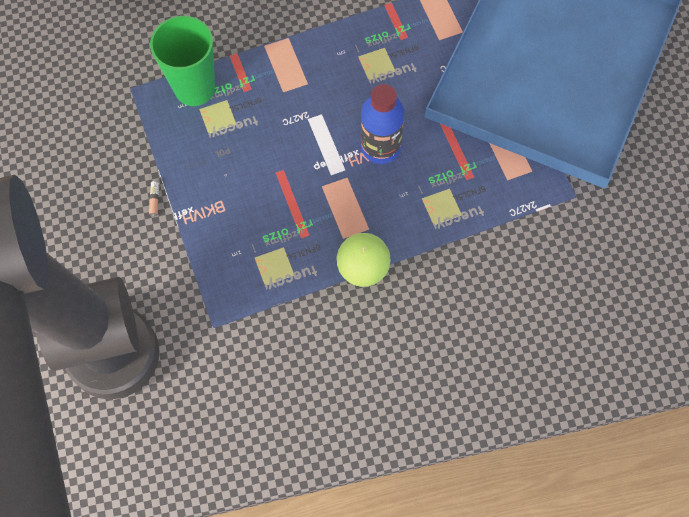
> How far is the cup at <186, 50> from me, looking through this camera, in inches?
49.1
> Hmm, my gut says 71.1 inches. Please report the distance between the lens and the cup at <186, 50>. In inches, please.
49.1
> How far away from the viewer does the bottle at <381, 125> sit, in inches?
45.3
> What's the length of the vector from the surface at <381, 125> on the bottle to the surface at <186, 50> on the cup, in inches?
11.2
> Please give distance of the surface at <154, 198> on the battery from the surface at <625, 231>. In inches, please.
23
